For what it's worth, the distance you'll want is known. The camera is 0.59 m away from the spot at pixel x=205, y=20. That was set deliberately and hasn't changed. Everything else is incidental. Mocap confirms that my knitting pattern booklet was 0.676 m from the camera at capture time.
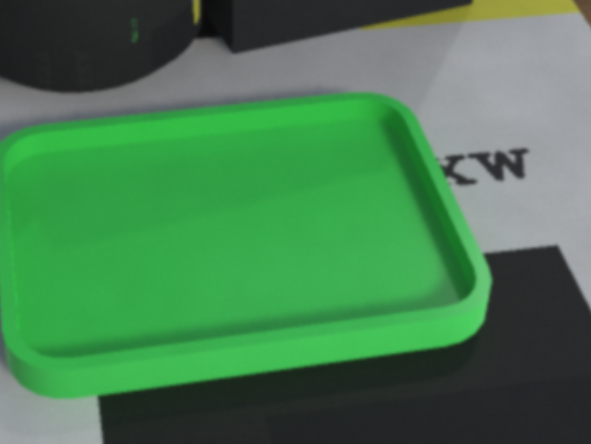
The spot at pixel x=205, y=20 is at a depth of 0.59 m.
